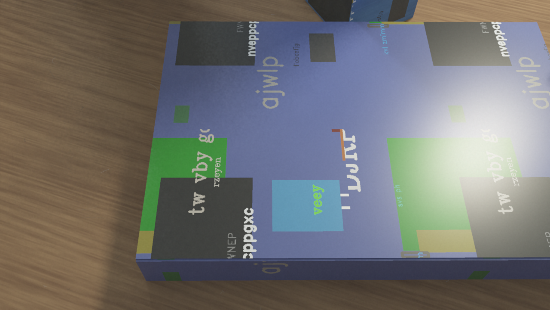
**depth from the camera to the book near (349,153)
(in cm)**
29.1

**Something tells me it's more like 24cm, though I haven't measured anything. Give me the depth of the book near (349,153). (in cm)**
29.1

